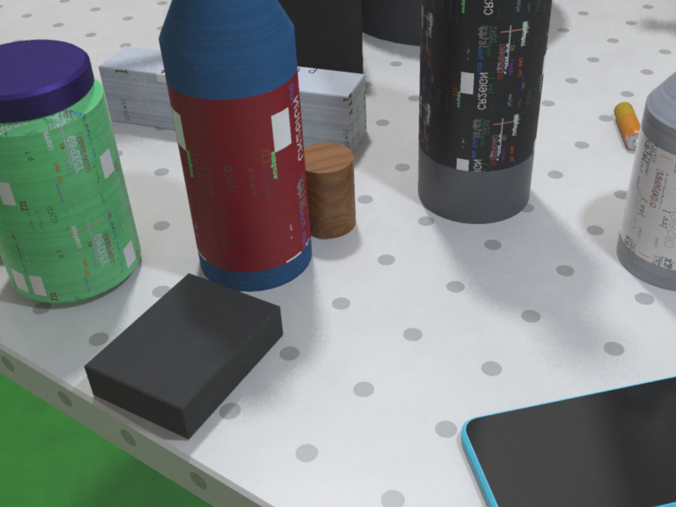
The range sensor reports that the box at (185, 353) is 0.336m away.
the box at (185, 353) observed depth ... 0.336m
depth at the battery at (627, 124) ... 0.484m
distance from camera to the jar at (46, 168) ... 0.344m
